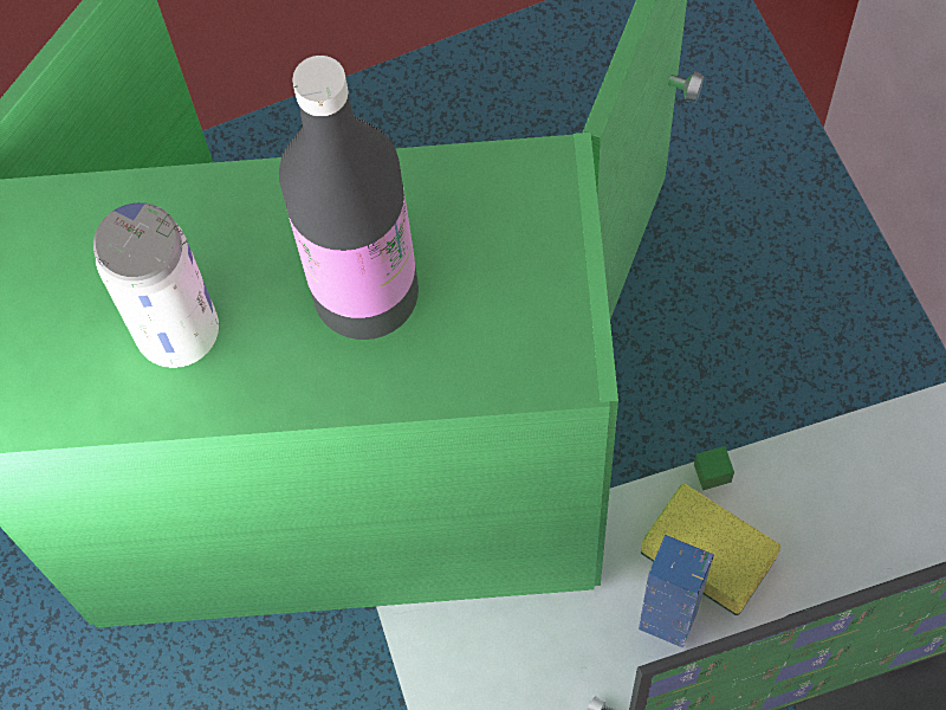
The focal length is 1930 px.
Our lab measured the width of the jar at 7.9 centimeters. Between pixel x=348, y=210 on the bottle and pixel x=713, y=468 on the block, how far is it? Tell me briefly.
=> Straight line: 98.6 centimeters.
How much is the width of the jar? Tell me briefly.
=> 7.9 centimeters
